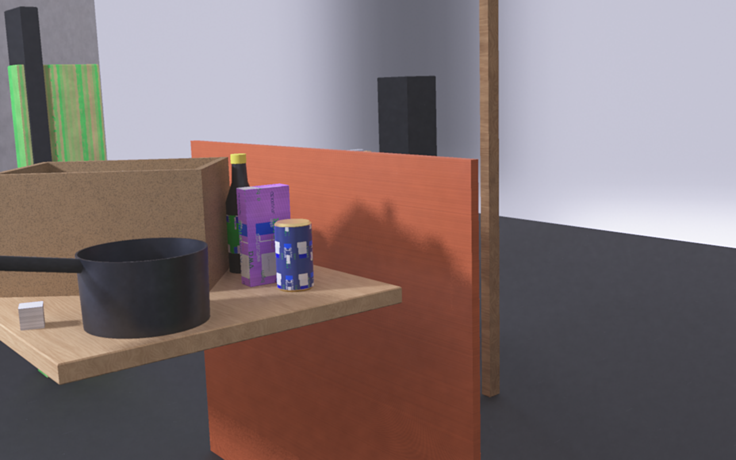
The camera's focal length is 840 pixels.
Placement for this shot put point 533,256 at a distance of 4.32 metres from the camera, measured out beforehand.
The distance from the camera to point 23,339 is 1.01 metres.
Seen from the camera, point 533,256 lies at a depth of 4.32 metres.
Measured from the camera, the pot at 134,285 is 0.99 metres away.
